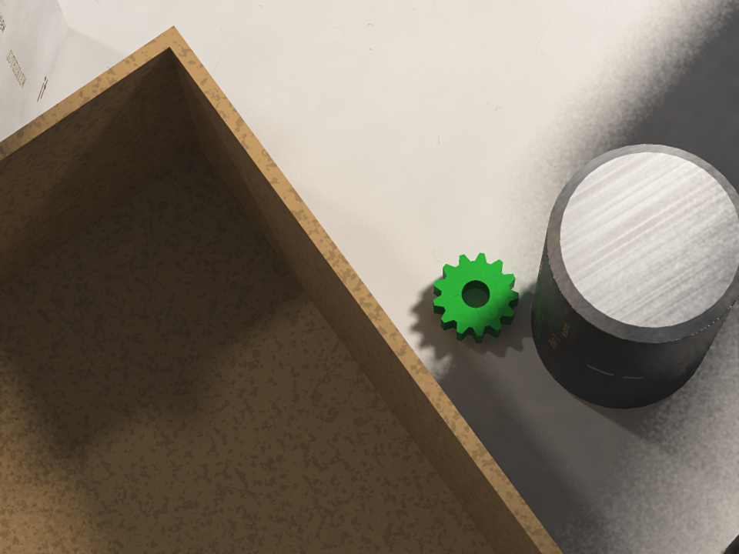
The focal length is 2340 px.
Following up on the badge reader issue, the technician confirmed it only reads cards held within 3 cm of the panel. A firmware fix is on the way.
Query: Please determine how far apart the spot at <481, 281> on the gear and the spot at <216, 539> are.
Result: roughly 13.5 cm
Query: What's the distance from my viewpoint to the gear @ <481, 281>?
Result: That's 85.9 cm.
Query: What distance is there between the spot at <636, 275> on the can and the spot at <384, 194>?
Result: Straight line: 16 cm.
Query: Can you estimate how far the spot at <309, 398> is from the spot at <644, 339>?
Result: My estimate is 16.1 cm.
